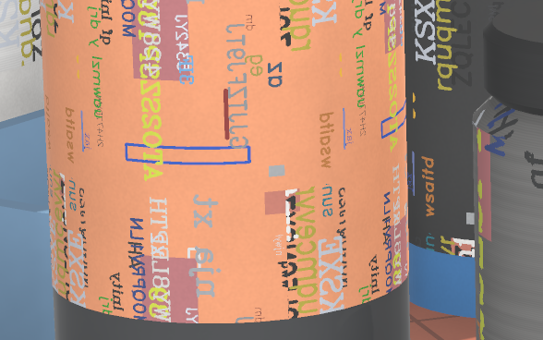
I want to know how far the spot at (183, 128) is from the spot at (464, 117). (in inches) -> 6
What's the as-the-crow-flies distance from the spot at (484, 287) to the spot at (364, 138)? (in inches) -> 1.5
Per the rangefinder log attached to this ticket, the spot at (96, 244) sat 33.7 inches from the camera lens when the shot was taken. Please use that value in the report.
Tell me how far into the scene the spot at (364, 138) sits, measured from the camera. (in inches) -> 33.6
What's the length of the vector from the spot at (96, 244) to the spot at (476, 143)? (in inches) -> 3.2
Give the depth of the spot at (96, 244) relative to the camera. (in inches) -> 33.7
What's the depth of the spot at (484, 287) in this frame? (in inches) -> 33.5
